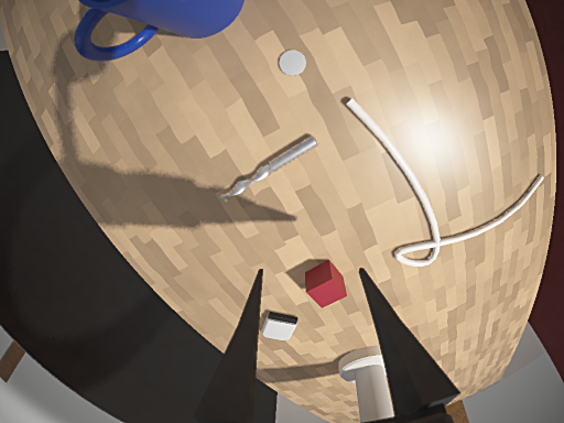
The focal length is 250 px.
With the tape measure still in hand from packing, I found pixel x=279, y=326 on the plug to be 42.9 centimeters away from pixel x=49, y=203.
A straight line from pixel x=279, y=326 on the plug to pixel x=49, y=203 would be 42.9 centimeters long.
